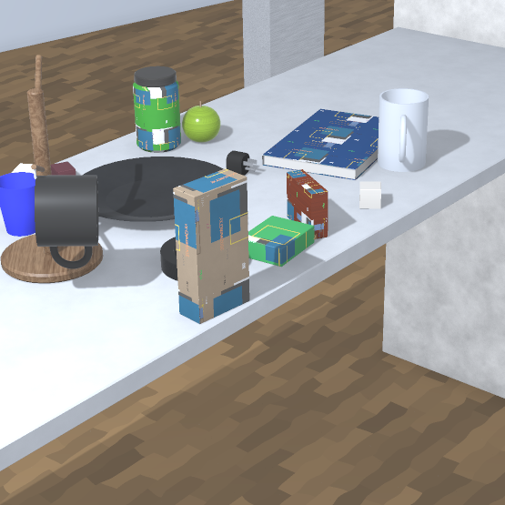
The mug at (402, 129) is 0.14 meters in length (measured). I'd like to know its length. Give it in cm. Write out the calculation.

Actual size = 14.0 cm (your figure)
So the length is 14.0 cm.
